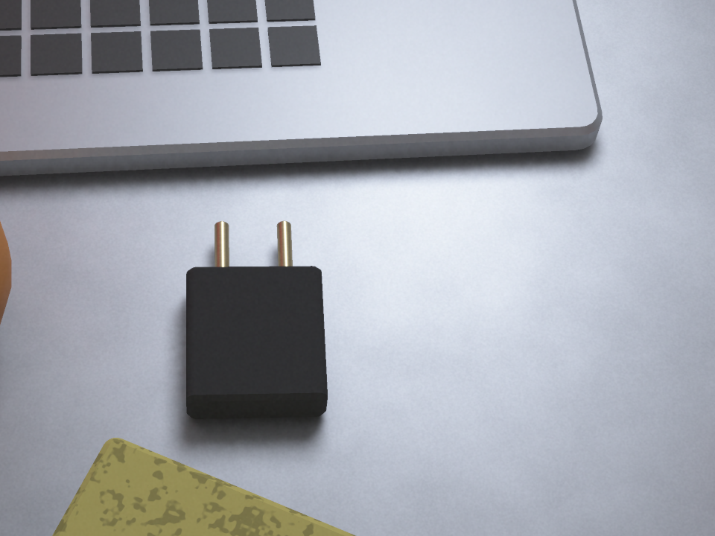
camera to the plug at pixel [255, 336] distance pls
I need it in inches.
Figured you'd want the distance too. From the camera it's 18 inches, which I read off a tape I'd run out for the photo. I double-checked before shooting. 18 inches
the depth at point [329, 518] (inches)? approximately 17.5 inches
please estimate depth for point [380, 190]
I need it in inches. approximately 19.8 inches
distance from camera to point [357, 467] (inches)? approximately 17.8 inches
